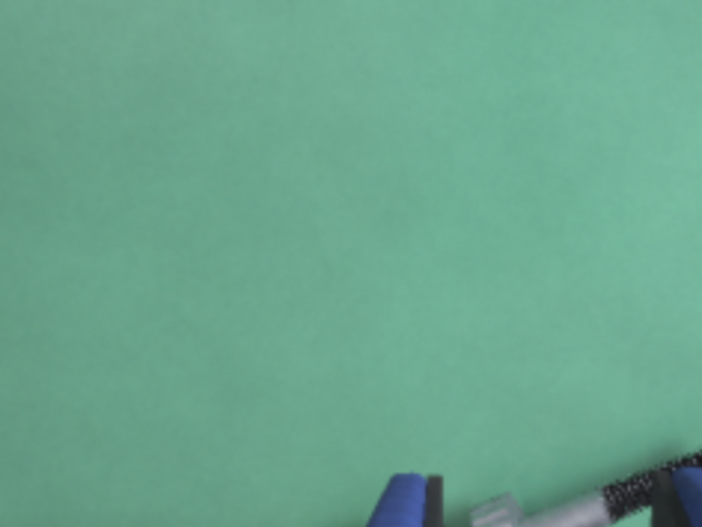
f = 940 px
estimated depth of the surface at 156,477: 0.239m
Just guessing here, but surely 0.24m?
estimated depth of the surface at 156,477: 0.239m
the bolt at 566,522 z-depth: 0.208m
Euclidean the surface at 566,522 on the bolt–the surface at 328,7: 0.124m
